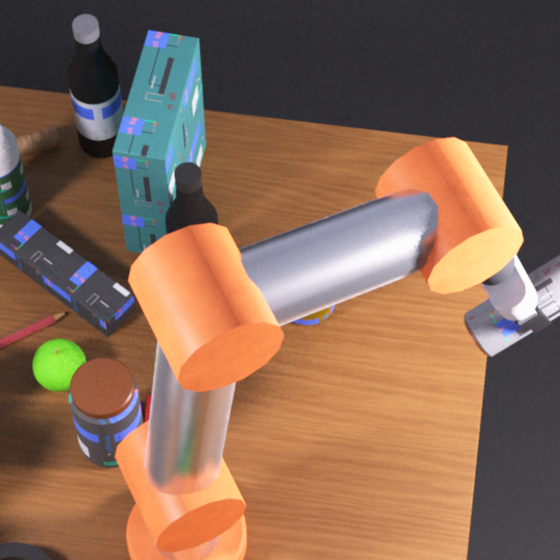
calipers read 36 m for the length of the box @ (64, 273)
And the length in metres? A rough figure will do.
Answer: It looks closer to 0.2 m, so I'd double-check that 36 m.
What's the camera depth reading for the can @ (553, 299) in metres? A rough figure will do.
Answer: Depth: 1.8 m.
